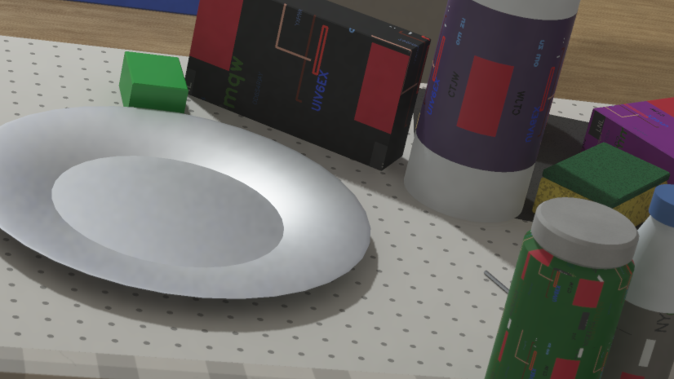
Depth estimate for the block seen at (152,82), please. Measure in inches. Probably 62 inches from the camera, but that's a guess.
56 inches

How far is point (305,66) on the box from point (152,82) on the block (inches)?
4.4 inches

